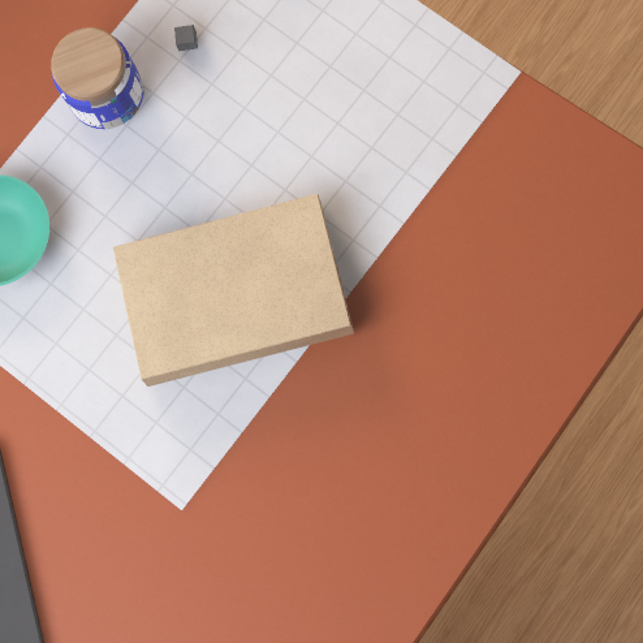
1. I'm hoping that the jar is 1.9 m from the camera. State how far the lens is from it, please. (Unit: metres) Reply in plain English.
It's about 2.1 m away.
